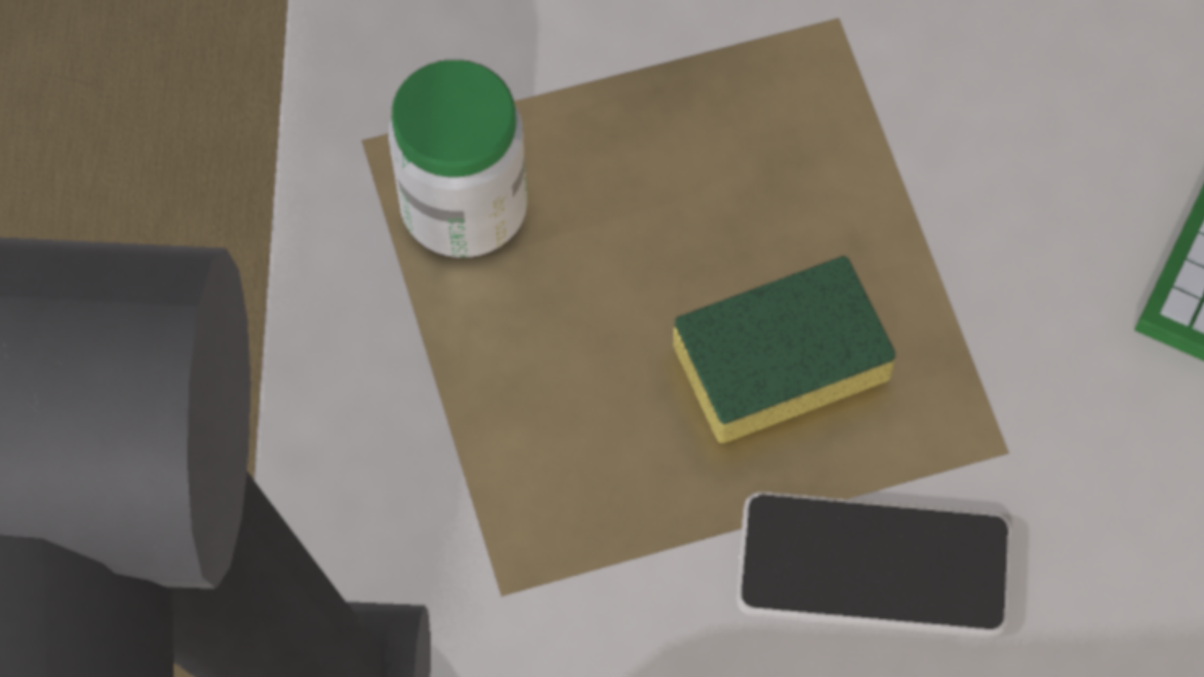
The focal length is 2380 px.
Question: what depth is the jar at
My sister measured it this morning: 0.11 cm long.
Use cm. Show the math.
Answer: 0.11 cm can't be right, so I'll go by the picture.
Real size ≈ 10.9 cm
Edge pixels: (443, 61), (475, 254)
Size in pixels = sqrt((475 - 443)^2 + (254 - 61)^2) = 196 px
Depth = focal length * real size / size in pixels = 2380 * 10.9 / 196 = 132.4 cm
